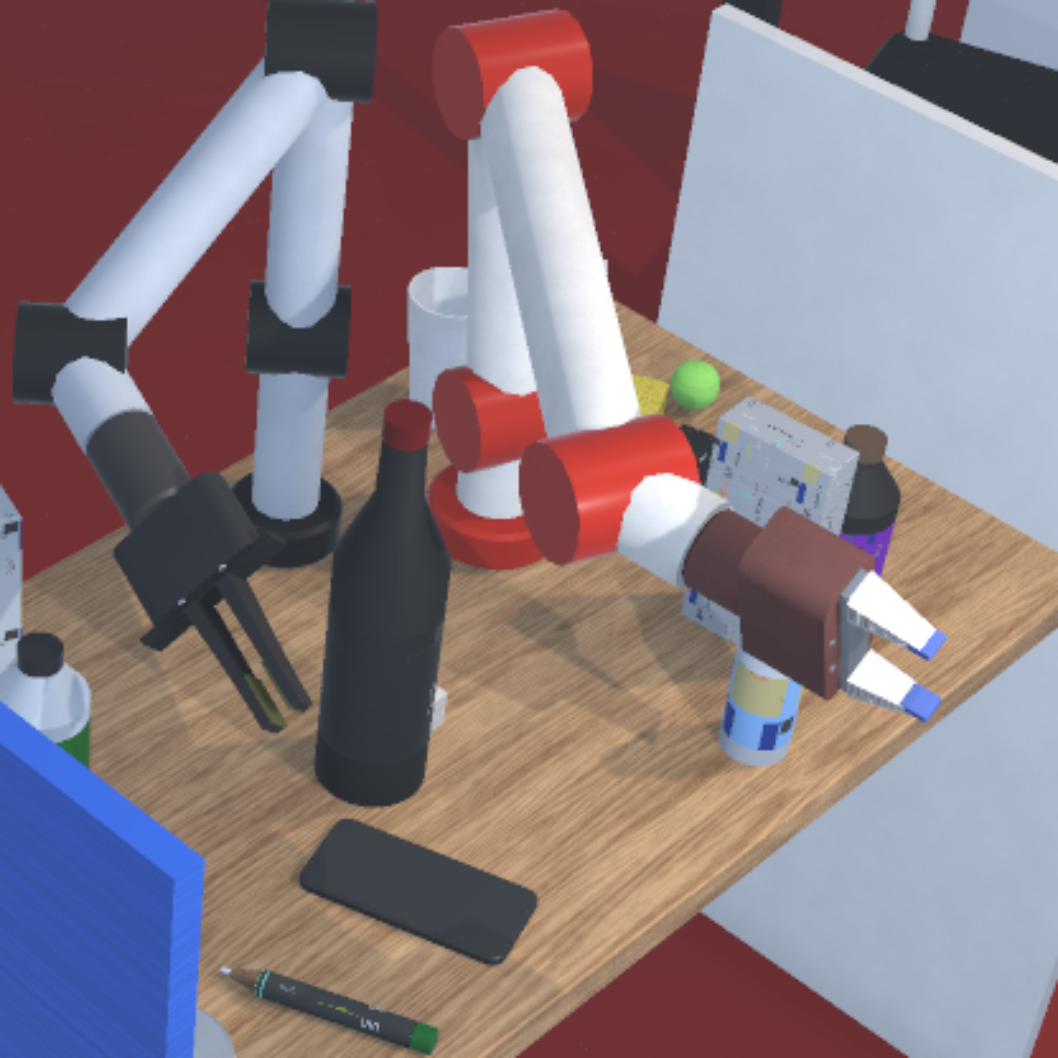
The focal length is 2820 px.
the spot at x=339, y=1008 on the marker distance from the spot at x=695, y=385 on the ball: 0.71 m
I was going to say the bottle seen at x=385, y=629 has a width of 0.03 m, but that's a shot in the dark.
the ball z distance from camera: 2.23 m
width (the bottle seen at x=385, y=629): 0.07 m
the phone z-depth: 1.83 m
